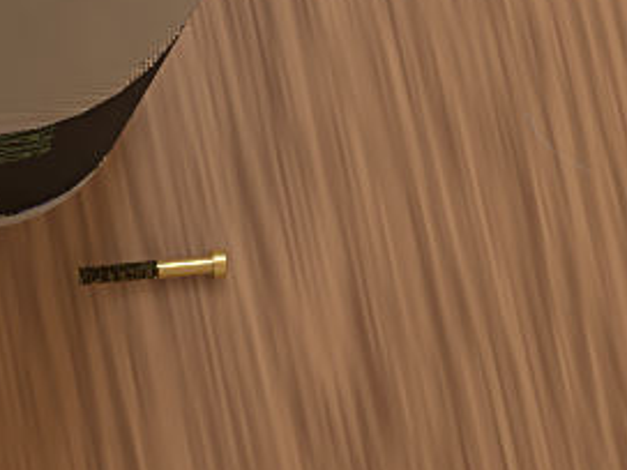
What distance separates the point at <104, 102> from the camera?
About 16.1 cm
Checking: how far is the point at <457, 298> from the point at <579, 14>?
About 7 cm
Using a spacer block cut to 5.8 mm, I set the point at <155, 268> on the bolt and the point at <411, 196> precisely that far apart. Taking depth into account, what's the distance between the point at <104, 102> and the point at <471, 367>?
About 13.5 cm
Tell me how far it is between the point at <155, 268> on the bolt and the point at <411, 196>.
That 5.8 mm doesn't fit this picture. I'd estimate 5.8 cm.
